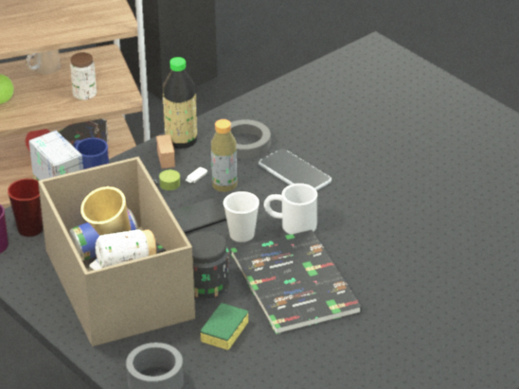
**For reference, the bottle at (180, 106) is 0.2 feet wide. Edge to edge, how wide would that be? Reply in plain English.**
The true width of the bottle at (180, 106) is 0.2 feet.

